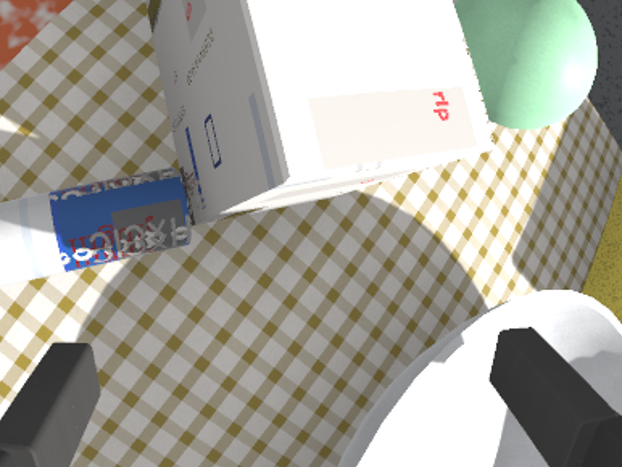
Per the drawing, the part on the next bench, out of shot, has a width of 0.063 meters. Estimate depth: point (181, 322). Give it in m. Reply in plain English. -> 0.137 meters from the camera.
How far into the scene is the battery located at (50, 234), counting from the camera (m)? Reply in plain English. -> That's 0.105 meters.
